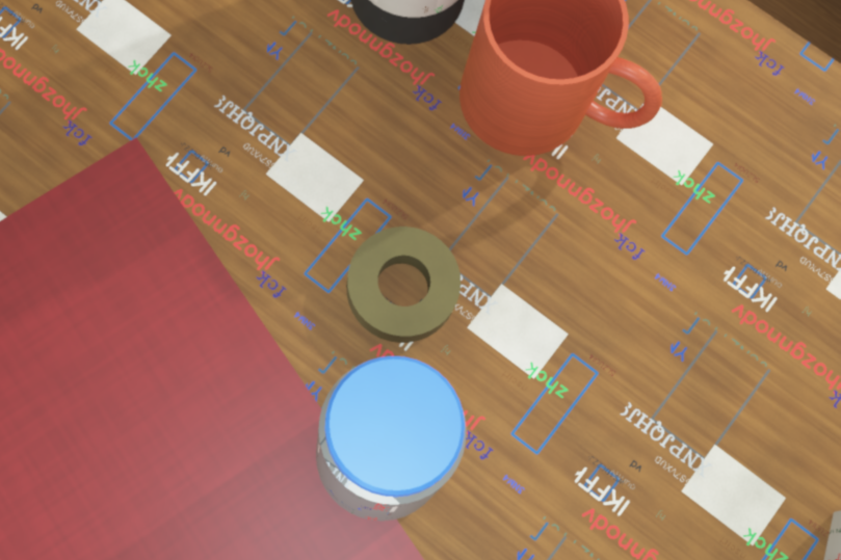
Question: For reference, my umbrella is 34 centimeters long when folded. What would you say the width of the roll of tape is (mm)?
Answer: 68 mm.

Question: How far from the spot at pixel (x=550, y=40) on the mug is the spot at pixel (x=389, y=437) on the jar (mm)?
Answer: 317 mm.

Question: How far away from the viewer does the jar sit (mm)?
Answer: 670 mm.

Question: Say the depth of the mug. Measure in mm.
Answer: 856 mm.

